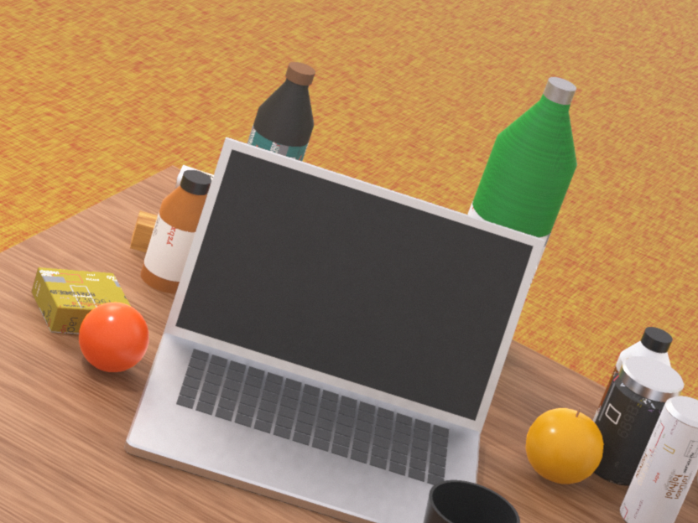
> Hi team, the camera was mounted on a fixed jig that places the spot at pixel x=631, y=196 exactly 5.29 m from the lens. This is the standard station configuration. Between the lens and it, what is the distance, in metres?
5.29 m
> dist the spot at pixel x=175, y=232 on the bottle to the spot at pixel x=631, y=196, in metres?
around 3.07 m
